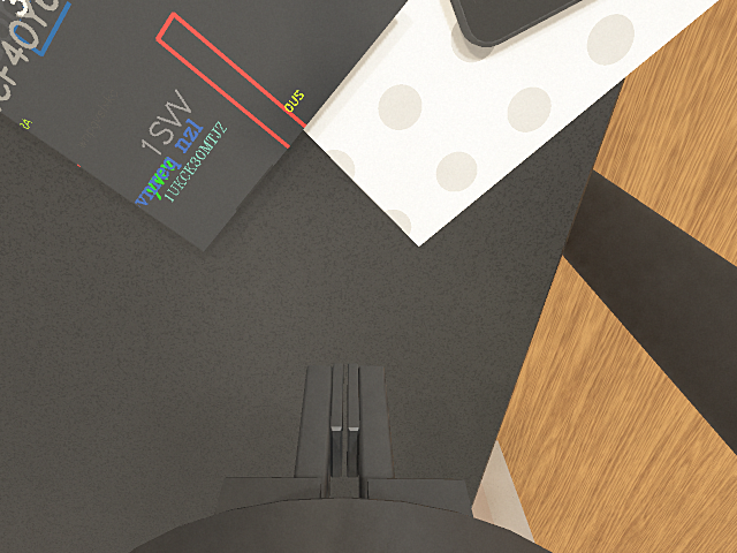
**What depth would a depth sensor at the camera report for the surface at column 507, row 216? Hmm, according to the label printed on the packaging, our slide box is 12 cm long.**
Roughly 23.7 cm from the viewpoint.

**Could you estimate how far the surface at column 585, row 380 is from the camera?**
It's about 152.4 cm away.

